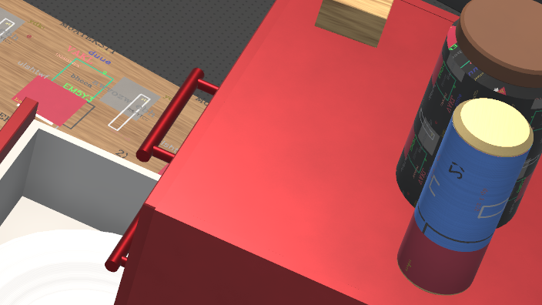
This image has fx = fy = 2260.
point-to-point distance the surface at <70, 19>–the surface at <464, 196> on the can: 1.9m
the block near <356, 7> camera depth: 1.7m
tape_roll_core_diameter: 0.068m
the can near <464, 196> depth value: 1.4m
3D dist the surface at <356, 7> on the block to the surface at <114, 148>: 0.5m
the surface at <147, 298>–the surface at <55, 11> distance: 1.7m
